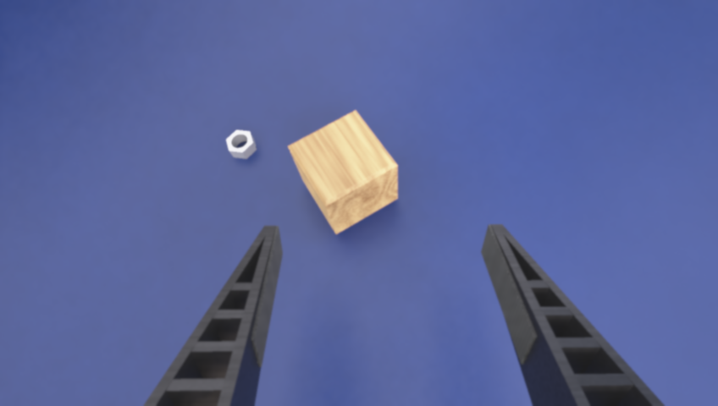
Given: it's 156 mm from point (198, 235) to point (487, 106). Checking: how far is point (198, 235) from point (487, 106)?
156 mm.
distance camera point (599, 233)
About 174 mm.
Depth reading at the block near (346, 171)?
About 160 mm.
